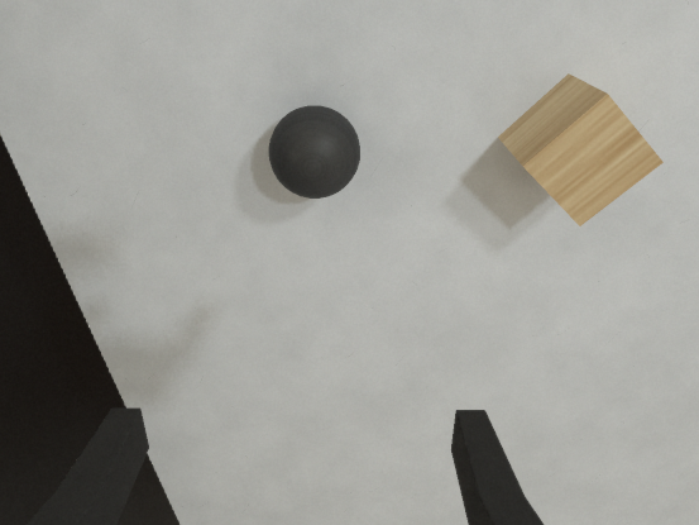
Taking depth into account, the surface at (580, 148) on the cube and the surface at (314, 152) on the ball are 14.9 centimeters apart.
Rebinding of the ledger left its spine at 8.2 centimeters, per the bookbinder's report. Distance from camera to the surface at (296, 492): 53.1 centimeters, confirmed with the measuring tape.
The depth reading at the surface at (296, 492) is 53.1 centimeters.
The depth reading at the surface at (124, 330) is 42.8 centimeters.
